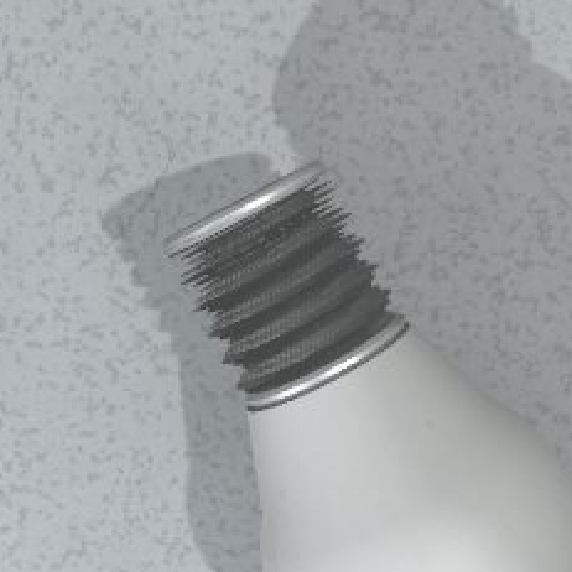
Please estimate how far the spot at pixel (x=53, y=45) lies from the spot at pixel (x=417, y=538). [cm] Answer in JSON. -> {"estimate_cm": 9.5}
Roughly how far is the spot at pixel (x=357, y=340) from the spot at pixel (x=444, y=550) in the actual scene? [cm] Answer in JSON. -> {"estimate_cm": 3.1}
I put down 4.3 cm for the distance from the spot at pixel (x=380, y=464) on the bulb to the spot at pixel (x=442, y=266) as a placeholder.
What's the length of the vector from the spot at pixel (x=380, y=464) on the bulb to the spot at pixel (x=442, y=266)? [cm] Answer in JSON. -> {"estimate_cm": 4.5}
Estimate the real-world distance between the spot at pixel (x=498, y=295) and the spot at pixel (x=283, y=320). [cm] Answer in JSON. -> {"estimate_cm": 4.4}
